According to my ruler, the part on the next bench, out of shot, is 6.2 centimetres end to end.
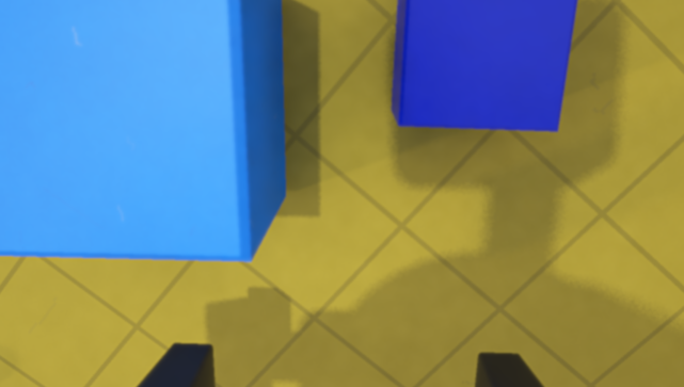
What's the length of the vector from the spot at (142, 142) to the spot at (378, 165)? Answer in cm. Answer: 6
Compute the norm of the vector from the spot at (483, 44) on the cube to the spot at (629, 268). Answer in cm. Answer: 7.4
